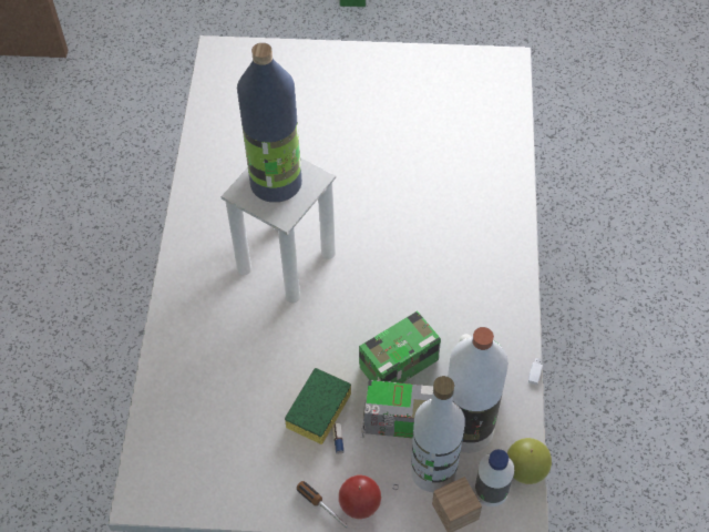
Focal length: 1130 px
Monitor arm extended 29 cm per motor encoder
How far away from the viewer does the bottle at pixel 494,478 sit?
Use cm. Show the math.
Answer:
Physical size ≈ 5.3 cm
Edges: (477, 474), (511, 481)
Size in the image = √((511 − 477)² + (481 − 474)²) = 35 px
Depth = focal length × physical size / size in the image = 1130 × 5.3 / 35 = 171.1 cm
